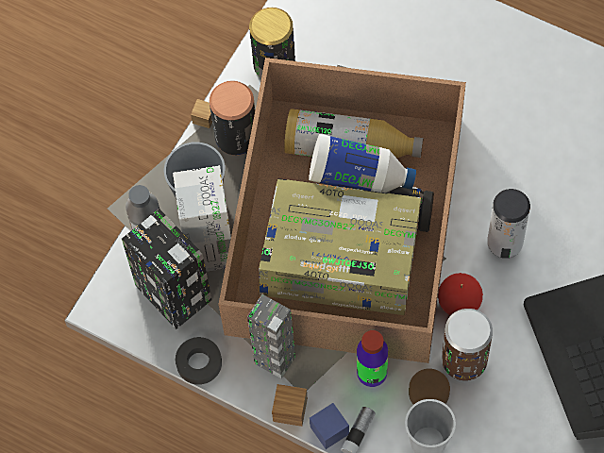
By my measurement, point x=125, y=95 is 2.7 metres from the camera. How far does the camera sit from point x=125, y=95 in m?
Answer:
2.7
